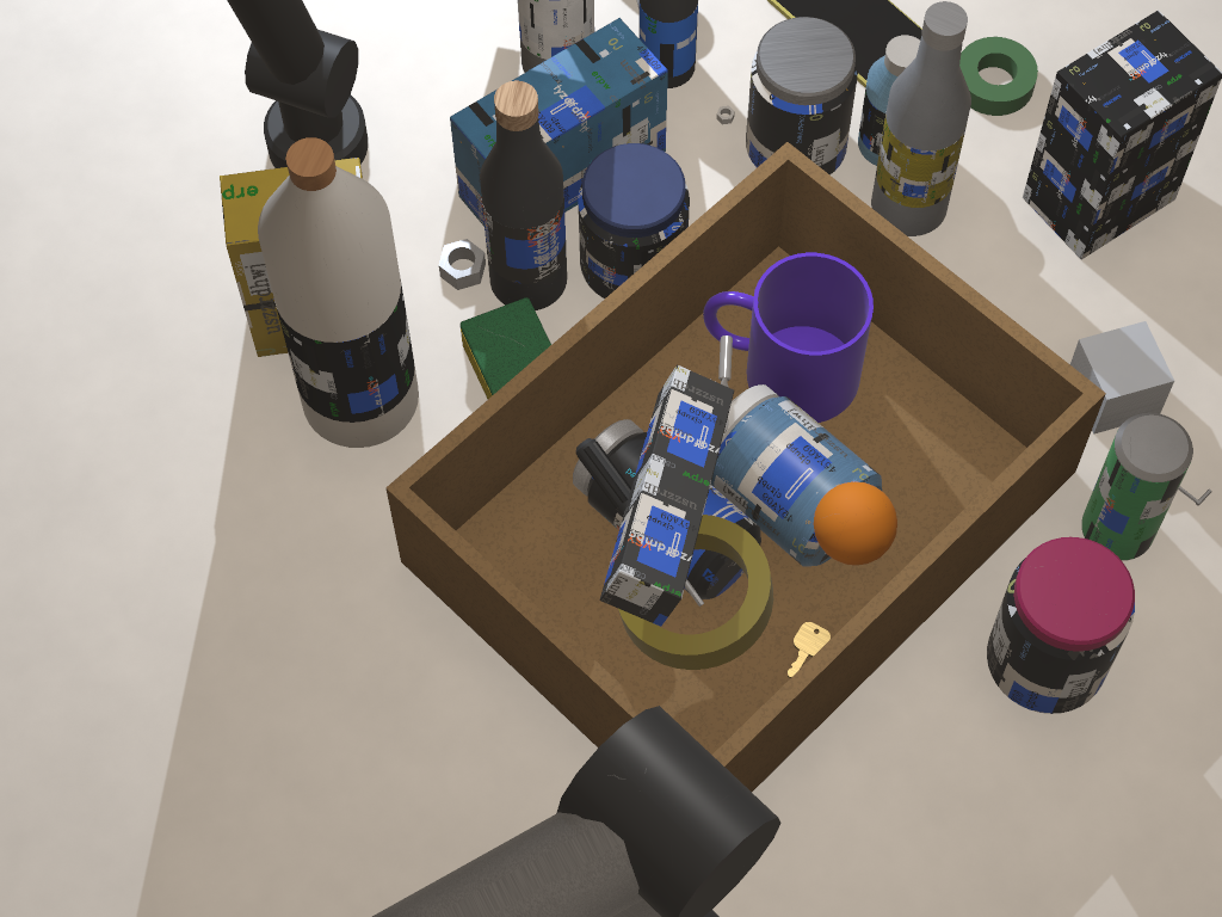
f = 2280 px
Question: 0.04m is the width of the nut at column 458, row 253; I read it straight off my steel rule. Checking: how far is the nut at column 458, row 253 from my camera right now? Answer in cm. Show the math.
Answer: Physical size = 4.0 cm (as stated)
Opposite edges: (439, 271), (485, 257)
Apparent size = sqrt((485 - 439)^2 + (271 - 257)^2) = 48 px
Distance from the camera = focal length * physical size / apparent size = 2280 * 4.0 / 48 = 190.0 cm
